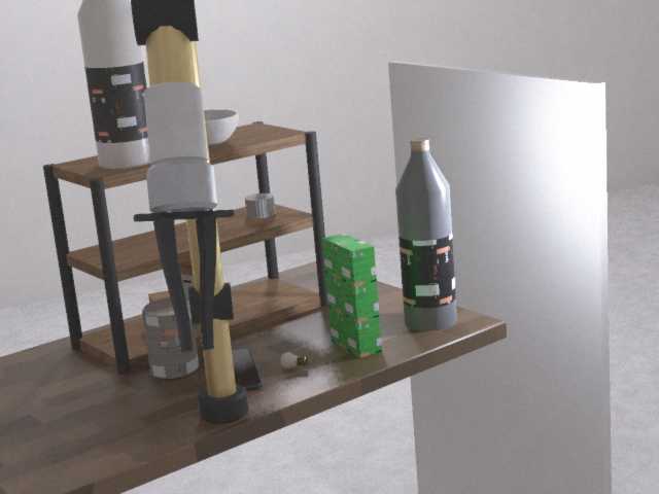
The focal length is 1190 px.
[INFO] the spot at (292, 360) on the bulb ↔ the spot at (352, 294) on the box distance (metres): 0.14
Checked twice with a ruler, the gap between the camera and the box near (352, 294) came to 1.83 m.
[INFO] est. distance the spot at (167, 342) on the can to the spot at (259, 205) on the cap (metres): 0.35
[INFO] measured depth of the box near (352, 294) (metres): 1.83
